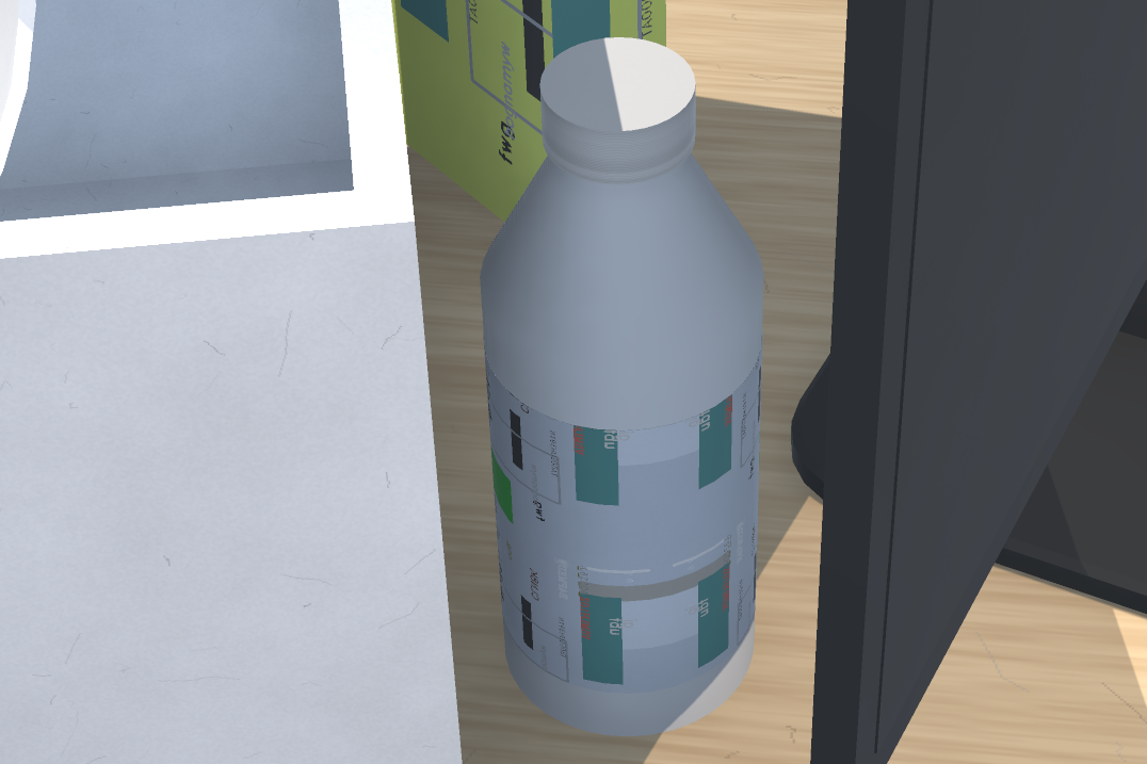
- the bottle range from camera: 0.54 meters.
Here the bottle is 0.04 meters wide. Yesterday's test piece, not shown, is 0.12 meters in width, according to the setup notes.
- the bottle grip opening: 0.04 meters.
